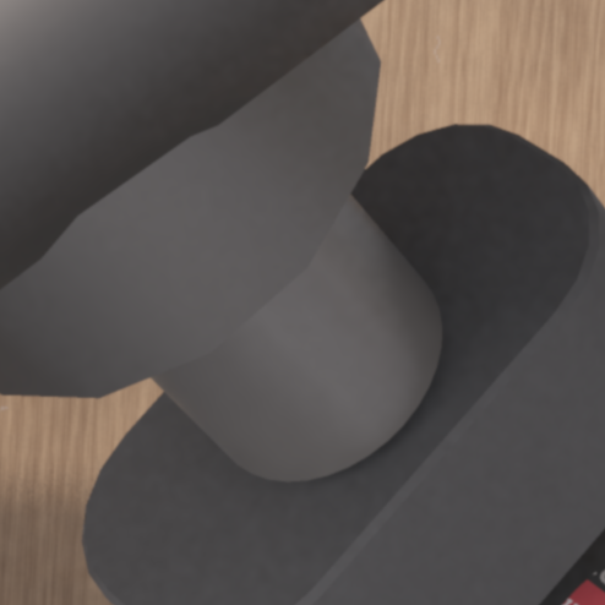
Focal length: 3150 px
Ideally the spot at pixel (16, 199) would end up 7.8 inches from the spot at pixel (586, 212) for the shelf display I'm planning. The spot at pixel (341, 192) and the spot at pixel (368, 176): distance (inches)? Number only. 3.7
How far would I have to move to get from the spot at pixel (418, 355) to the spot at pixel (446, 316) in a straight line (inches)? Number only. 0.6
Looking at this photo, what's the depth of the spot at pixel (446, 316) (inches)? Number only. 20.6
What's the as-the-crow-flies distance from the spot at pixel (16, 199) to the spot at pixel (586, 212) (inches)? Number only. 5.5
